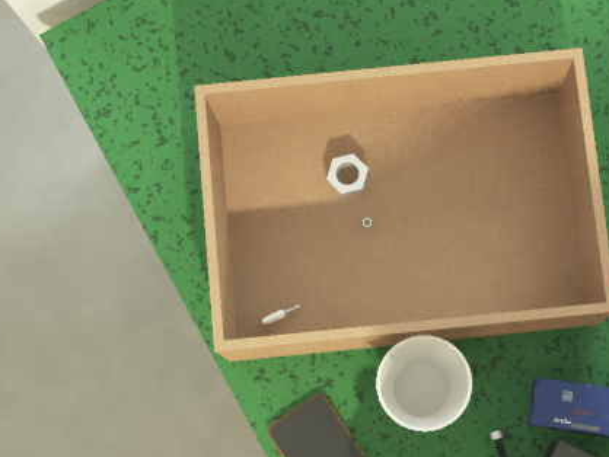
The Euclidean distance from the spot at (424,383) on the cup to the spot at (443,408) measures 0.033 m.
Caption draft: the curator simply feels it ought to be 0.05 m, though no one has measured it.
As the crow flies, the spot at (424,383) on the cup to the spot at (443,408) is 0.033 m.
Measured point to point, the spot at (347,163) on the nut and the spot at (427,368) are 0.229 m apart.
